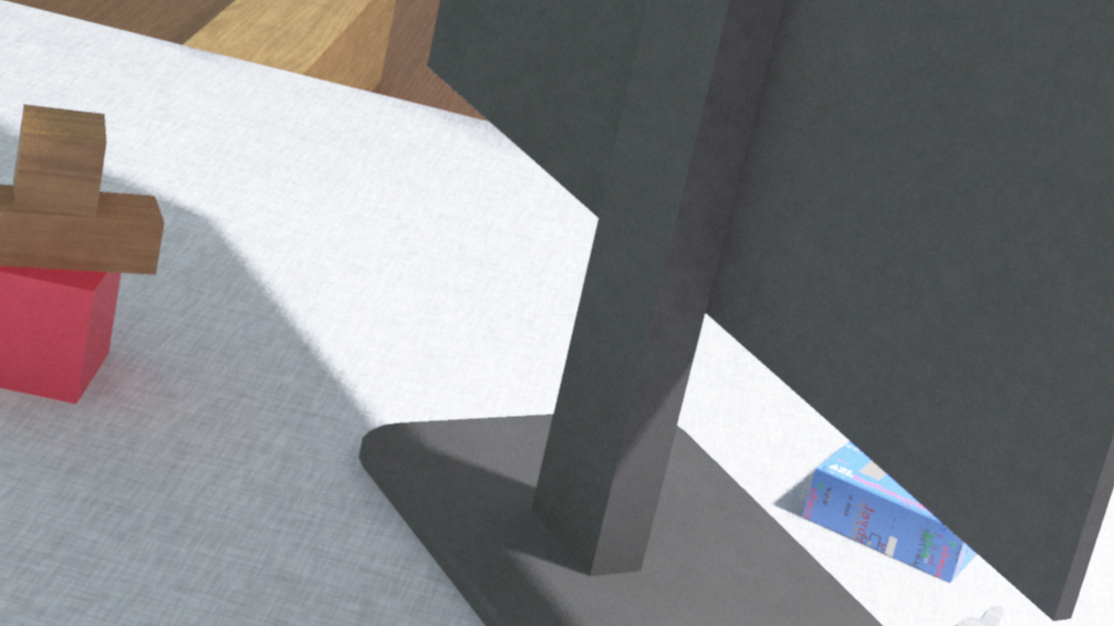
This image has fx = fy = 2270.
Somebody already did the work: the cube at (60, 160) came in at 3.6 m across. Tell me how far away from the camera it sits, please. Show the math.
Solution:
3.6 m can't be right, so I'll go by the picture.
True size: about 3.6 cm
Edge pixels: (17, 155), (102, 166)
Size in the image = sqrt((102 - 17)^2 + (166 - 155)^2) = 86 px
Depth = focal length * true size / size in the image = 2270 * 3.6 / 86 = 95.0 cm
